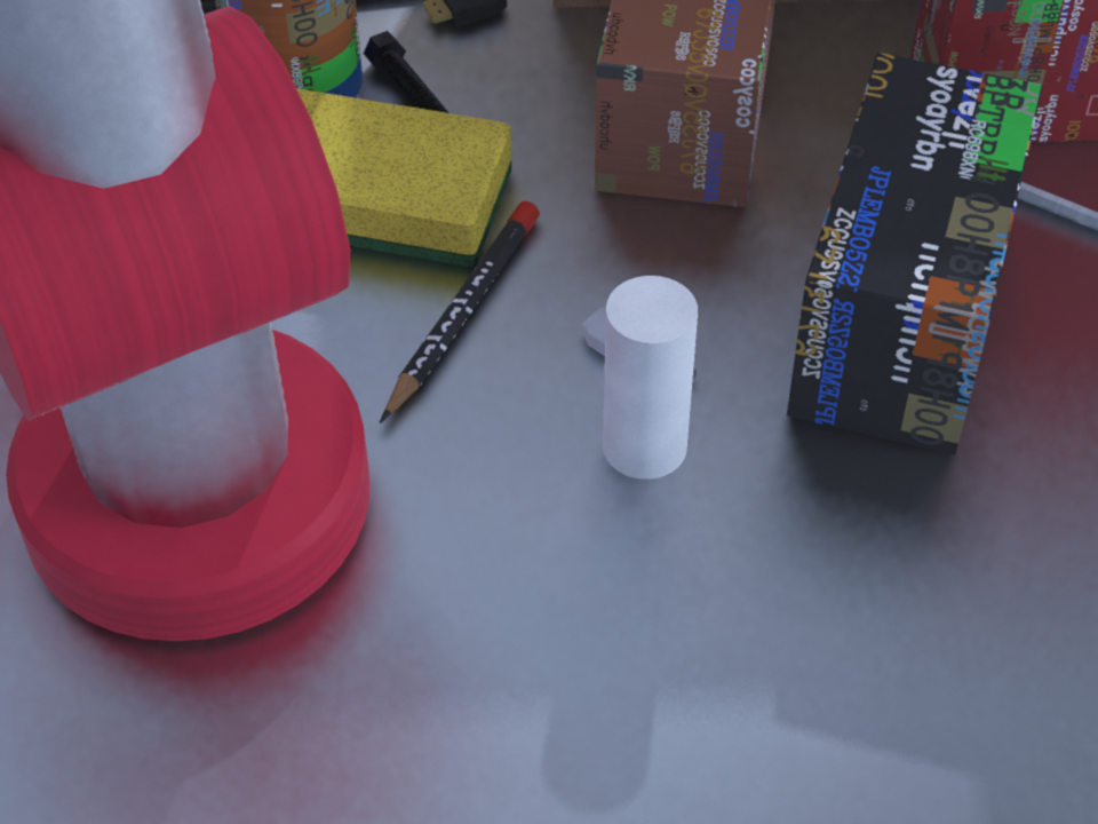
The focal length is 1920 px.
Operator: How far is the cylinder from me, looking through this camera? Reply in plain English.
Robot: Along the camera's viewing axis, the cylinder is 68.8cm out.
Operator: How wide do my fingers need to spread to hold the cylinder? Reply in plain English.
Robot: The true width of the cylinder is 3.2cm.
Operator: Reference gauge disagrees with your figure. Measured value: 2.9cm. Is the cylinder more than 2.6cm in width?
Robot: yes
